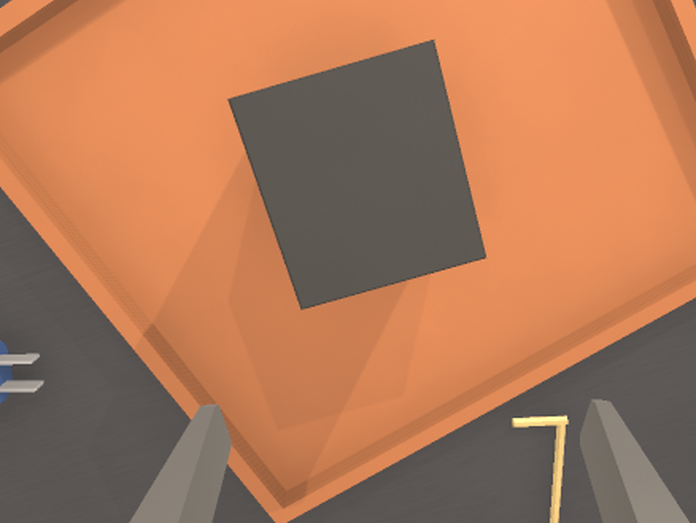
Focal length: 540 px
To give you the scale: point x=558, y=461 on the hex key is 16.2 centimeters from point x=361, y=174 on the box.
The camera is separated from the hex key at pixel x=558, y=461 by 21.7 centimeters.
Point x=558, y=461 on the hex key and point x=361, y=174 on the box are 16.2 centimeters apart.
